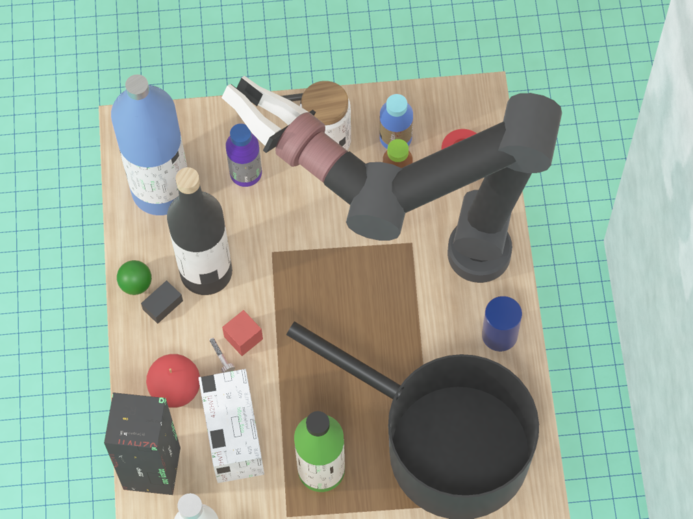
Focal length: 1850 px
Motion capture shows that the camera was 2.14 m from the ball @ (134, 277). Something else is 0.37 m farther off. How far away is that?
2.51 m
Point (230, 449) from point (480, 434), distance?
0.29 m
